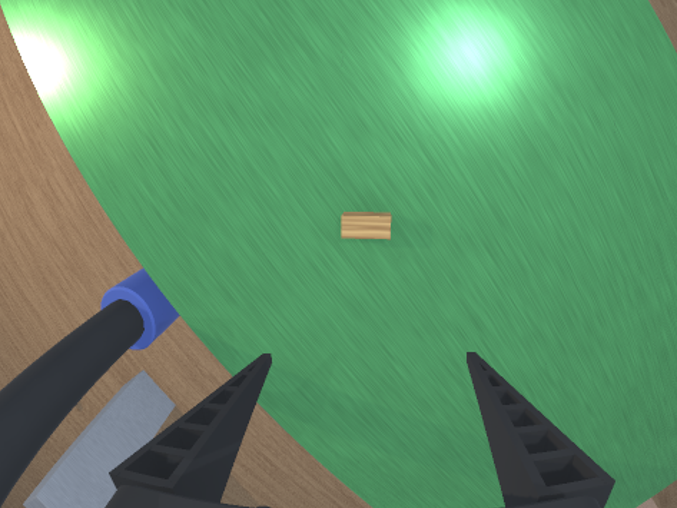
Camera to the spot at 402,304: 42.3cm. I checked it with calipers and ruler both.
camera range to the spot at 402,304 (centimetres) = 42.3
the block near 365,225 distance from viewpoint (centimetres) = 38
